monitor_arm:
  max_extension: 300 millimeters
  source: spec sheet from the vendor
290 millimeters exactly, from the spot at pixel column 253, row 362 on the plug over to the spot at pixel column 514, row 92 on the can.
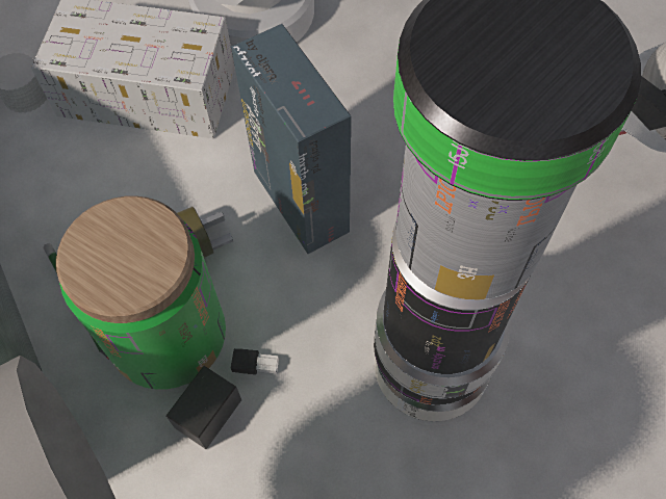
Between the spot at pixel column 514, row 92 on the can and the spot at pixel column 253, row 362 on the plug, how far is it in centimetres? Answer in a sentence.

Taking depth into account, the spot at pixel column 253, row 362 on the plug and the spot at pixel column 514, row 92 on the can are 29 cm apart.

